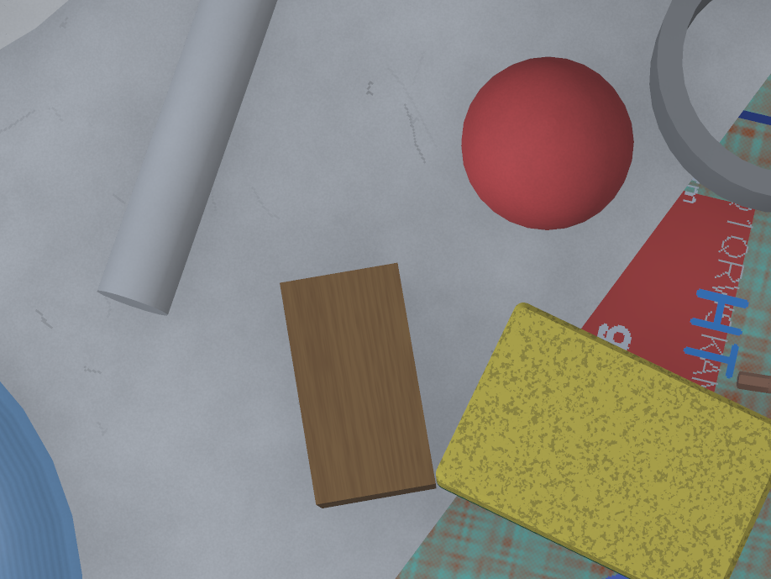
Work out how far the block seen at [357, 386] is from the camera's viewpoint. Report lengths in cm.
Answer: The camera is 59.9 cm from the block seen at [357, 386].
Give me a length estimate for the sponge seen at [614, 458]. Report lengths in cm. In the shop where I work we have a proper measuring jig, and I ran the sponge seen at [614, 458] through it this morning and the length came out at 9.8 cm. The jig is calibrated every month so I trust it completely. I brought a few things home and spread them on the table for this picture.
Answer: 9.8 cm end to end.
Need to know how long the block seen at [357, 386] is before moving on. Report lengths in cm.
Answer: It's 7.4 cm long.
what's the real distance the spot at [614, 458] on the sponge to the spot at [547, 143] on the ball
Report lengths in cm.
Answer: I get 10.2 cm.
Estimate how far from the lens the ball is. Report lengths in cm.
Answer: The camera is 58.4 cm from the ball.
